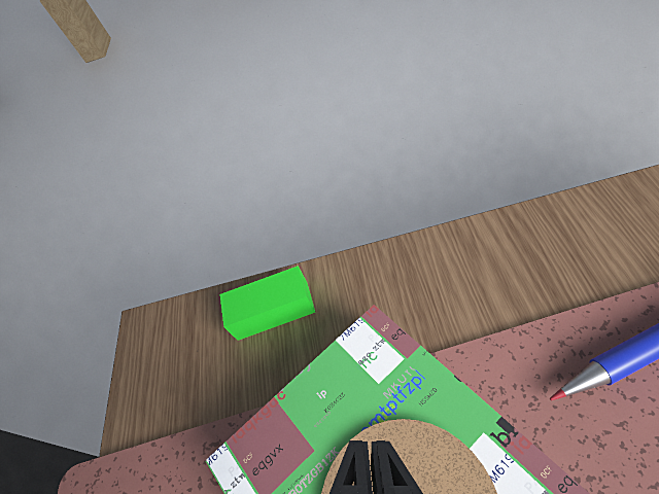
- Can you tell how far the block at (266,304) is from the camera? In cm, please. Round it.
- 31 cm
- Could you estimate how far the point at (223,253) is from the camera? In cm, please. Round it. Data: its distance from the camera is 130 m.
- That 130 m doesn't fit this picture. I'd estimate 126 cm.
